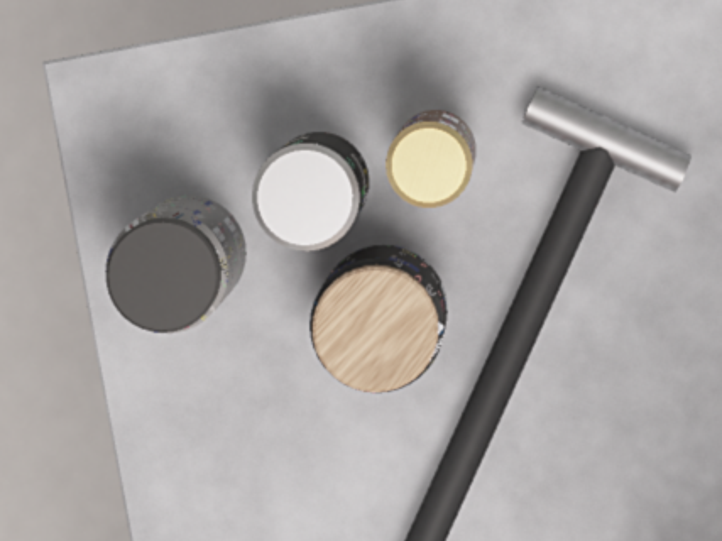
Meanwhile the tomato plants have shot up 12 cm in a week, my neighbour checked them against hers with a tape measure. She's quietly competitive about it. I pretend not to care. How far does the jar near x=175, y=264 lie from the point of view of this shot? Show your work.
Physical size ≈ 7.2 cm
Endpoints: (133, 221), (217, 305)
Size in pixels = √((217 - 133)² + (305 - 221)²) = 119 px
Focal length ≈ 2770 px
Distance = focal length · physical size / size in pixels = 2770 · 7.2 / 119 = 167.6 cm
